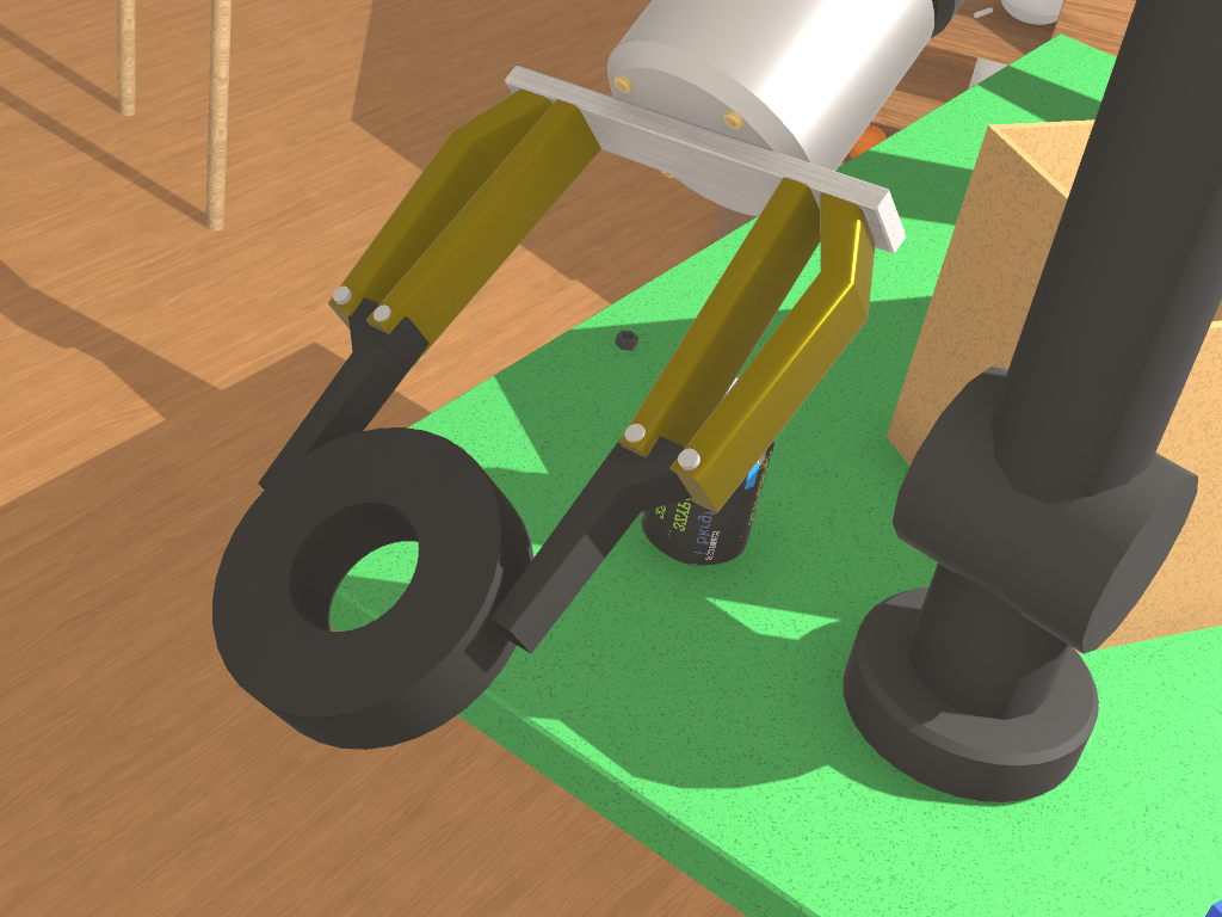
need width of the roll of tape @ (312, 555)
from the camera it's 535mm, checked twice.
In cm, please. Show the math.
Distance from the camera ~ 53.5 cm (given)
Edges: (262, 702), (487, 477)
Span in pixels = sqrt((487 - 262)**2 + (702 - 477)**2) = 318 px
Focal length ~ 1760 px
Real span = distance from the camera * span in pixels / focal length = 53.5 * 318 / 1760 = 9.7 cm
